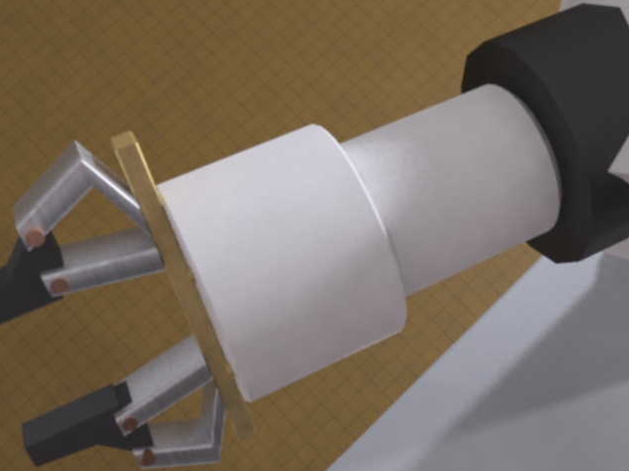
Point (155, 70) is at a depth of 1.573 metres.
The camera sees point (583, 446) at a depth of 0.577 metres.
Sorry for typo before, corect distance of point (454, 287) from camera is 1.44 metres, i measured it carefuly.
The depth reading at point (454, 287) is 1.44 metres.
